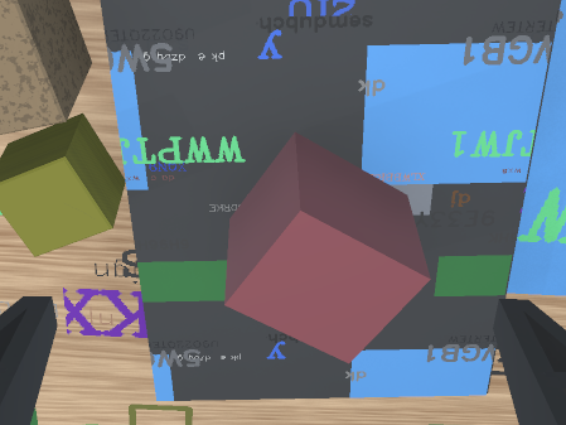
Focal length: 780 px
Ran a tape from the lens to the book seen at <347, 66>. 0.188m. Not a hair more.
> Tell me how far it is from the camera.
0.188m
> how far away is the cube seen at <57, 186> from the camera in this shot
about 0.188m
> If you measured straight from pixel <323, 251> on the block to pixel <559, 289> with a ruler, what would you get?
about 0.1m
